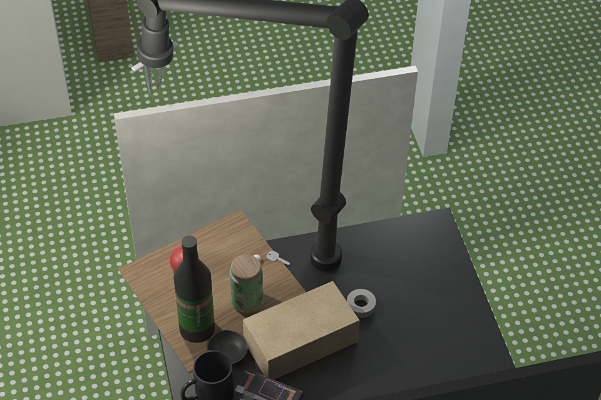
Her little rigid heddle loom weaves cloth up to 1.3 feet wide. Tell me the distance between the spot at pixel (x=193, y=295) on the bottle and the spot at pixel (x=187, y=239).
0.4 feet

